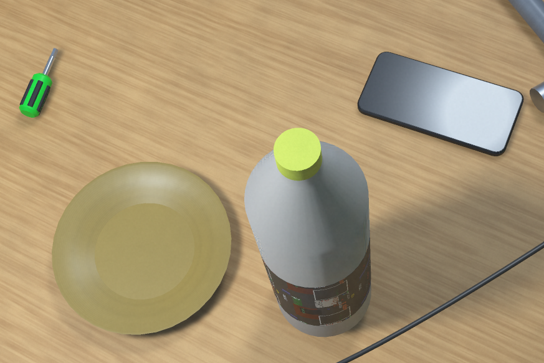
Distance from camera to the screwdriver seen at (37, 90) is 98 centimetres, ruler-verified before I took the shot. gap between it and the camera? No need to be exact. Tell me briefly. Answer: It's 98 centimetres away.
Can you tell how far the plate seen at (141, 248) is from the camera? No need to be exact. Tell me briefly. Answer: 92 centimetres from the camera.
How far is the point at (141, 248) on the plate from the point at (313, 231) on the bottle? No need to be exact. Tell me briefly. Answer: I get 32 centimetres.
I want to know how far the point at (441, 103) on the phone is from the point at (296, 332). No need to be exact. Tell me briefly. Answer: Straight line: 27 centimetres.
